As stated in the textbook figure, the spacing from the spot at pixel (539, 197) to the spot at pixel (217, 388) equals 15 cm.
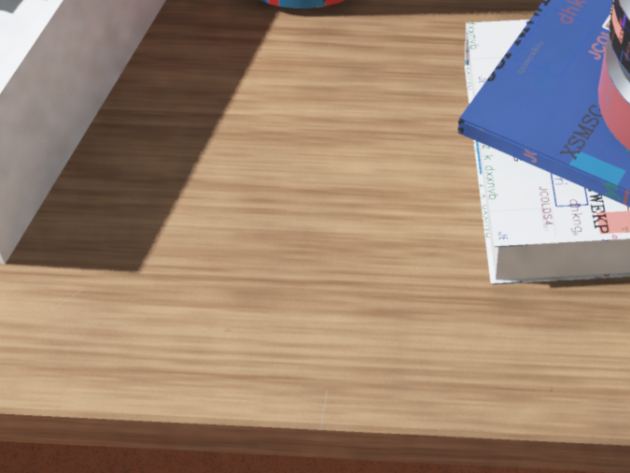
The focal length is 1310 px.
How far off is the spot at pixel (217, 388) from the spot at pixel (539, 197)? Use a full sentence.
Measured in 3D, the distance from the spot at pixel (539, 197) to the spot at pixel (217, 388) is 15 cm.
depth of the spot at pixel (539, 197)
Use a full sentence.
The camera is separated from the spot at pixel (539, 197) by 53 cm.
